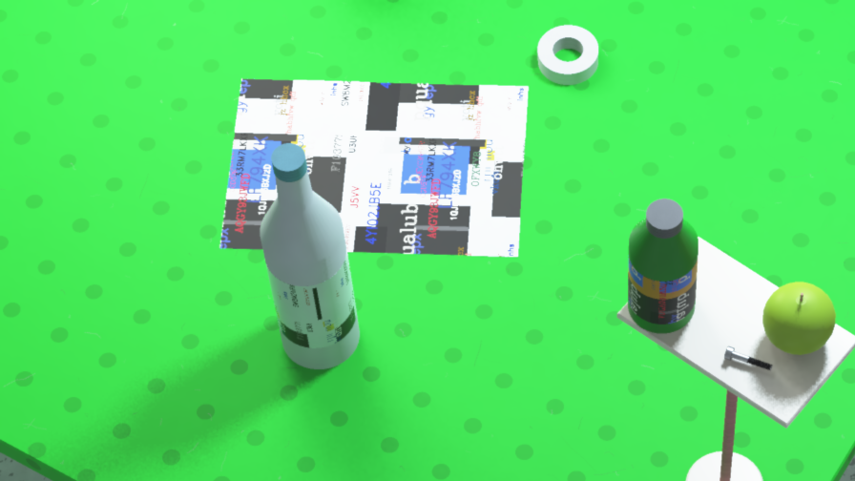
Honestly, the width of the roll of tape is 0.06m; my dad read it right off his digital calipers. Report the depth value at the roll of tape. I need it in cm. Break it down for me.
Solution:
True size = 6.0 cm (given)
Edge pixels: (538, 55), (597, 55)
Apparent size = 597 - 538 = 59 px
Focal length ≈ 2600 px
Depth = focal length · true size / apparent size = 2600 · 6.0 / 59 = 264.4 cm
